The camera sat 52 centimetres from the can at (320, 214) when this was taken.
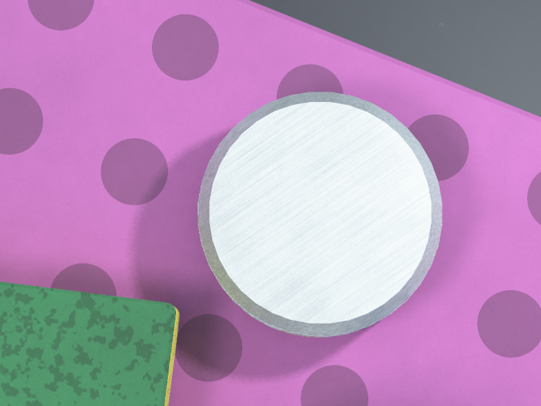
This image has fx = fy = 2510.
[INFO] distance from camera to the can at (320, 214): 52 centimetres
